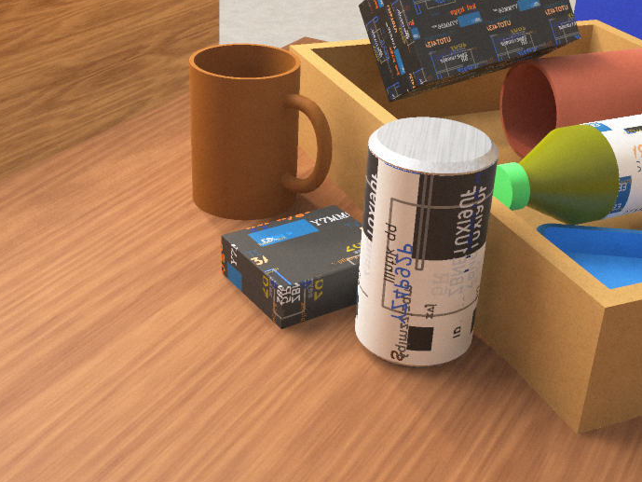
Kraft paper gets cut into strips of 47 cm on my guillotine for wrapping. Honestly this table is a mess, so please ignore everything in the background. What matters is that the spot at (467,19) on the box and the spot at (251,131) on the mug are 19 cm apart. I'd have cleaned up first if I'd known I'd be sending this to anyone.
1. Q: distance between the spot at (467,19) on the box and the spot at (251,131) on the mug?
19 cm
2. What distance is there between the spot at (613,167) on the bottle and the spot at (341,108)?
21 cm
